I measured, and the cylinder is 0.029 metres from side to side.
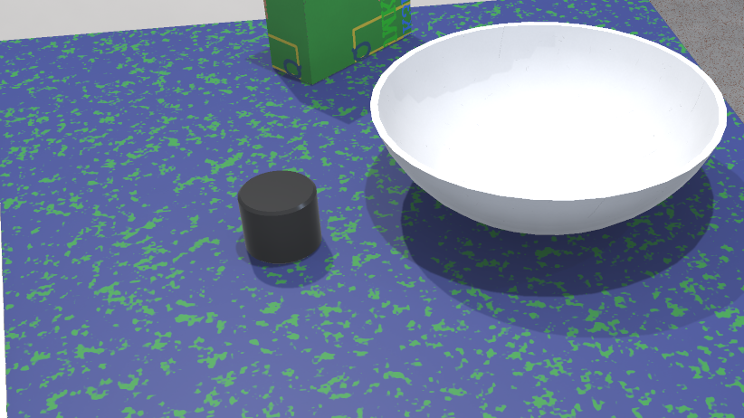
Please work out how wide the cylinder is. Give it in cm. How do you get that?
Physical size ≈ 2.9 cm (given)
There's nothing to calculate: the width is 2.9 cm.
